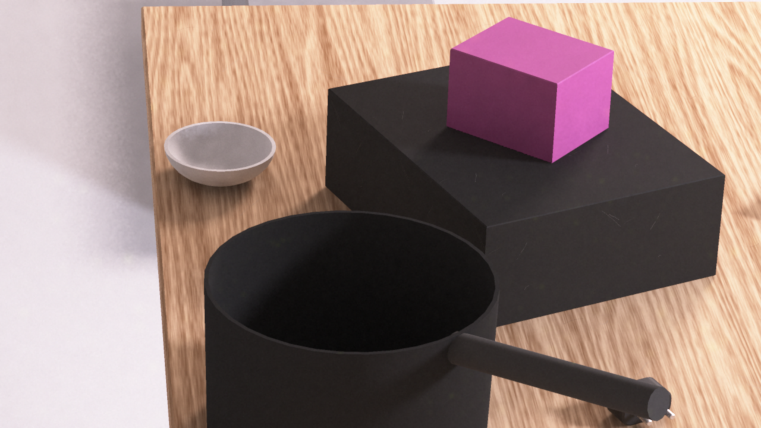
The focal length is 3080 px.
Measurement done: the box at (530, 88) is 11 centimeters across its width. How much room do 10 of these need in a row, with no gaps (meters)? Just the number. 1.1
